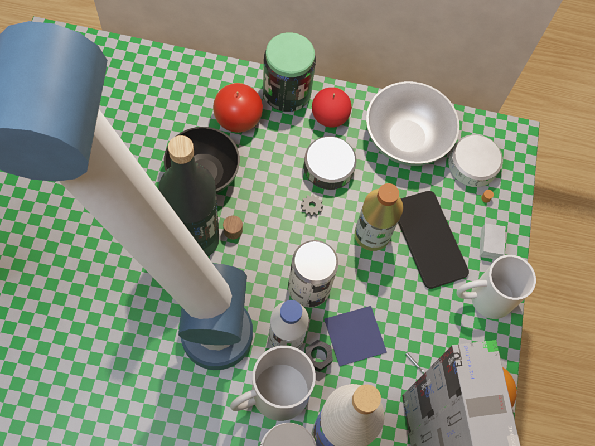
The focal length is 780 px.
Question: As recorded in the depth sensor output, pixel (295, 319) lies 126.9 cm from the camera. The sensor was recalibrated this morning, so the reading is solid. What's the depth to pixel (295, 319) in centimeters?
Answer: That's given as 126.9 cm.

